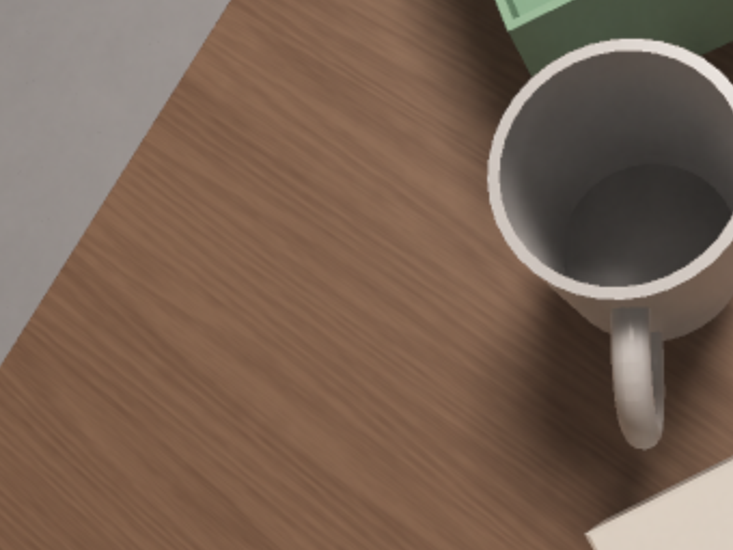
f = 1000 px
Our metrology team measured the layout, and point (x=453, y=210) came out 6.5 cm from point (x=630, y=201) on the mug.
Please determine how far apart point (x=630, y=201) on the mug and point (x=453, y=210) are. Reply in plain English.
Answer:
The Euclidean distance from point (x=630, y=201) on the mug to point (x=453, y=210) measures 6.5 cm.
